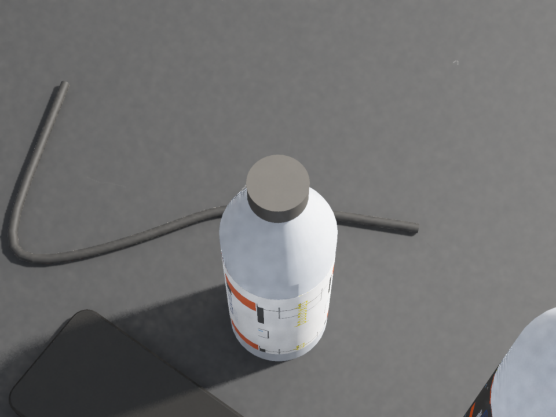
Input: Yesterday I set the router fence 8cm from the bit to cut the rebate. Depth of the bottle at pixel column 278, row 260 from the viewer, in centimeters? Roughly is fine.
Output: 50
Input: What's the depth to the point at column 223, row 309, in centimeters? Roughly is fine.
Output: 64
